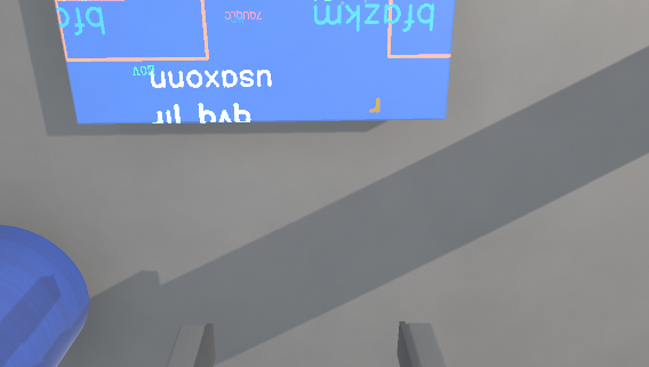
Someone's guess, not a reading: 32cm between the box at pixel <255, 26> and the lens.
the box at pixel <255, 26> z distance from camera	21.6cm
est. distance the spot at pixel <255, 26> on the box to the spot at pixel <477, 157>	13.3cm
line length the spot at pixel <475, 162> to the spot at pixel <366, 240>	7.1cm
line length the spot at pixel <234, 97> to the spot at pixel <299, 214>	8.5cm
